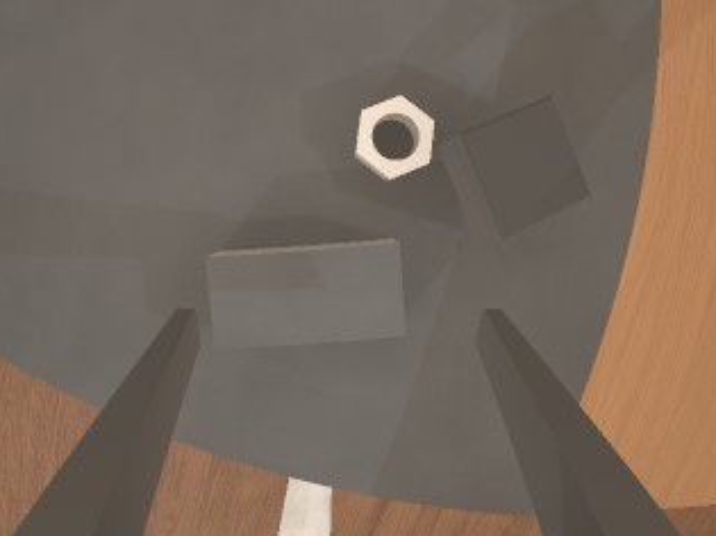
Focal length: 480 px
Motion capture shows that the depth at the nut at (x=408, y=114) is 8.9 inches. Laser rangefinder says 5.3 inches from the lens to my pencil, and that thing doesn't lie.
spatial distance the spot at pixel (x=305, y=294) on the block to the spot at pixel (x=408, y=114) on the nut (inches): 3.9
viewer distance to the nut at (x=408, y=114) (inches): 8.9
